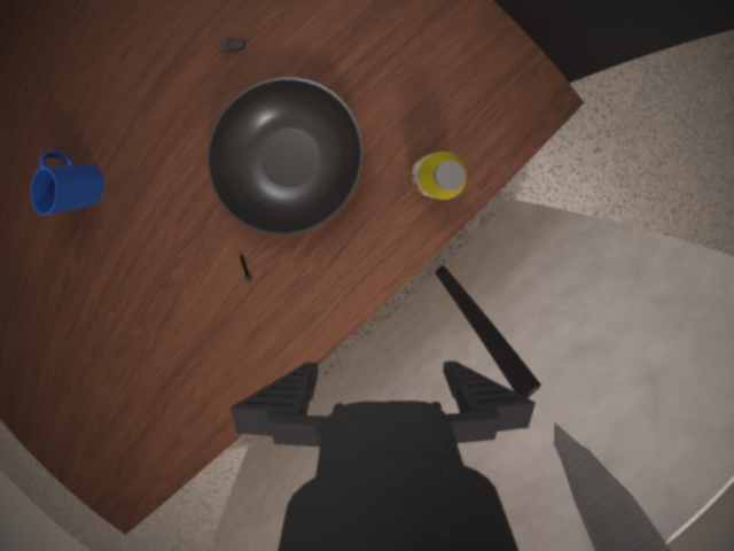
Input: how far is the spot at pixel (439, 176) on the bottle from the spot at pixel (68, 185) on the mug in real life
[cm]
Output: 48.1
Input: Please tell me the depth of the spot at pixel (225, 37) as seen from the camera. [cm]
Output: 37.7
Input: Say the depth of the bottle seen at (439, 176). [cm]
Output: 33.1
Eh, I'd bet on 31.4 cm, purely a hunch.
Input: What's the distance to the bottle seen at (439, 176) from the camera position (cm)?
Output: 33.1
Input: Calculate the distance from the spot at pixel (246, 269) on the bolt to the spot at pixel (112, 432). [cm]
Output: 52.2
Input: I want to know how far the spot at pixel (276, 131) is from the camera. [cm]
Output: 41.4
